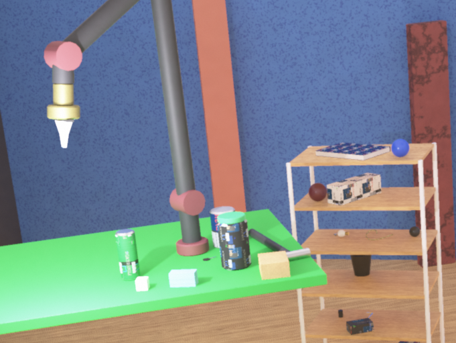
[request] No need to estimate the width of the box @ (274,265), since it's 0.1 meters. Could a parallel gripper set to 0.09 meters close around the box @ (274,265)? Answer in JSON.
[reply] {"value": false}
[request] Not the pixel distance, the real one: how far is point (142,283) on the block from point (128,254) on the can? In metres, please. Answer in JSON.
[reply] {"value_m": 0.15}
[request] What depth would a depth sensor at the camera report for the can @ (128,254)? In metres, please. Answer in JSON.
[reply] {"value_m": 3.61}
